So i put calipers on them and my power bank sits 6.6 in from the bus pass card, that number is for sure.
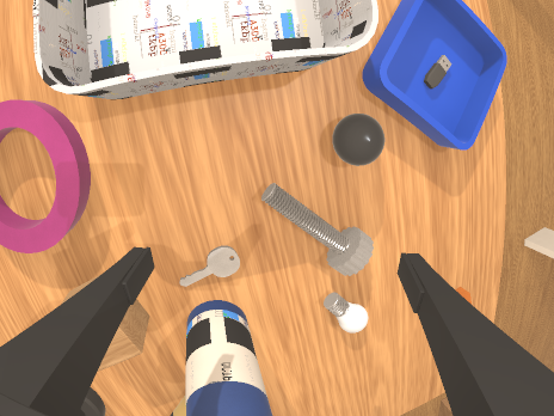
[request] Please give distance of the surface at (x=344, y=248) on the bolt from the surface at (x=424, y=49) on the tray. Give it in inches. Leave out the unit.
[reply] 7.3
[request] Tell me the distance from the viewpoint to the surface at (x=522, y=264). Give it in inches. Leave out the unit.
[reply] 64.8
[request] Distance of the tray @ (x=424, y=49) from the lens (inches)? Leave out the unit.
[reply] 9.7
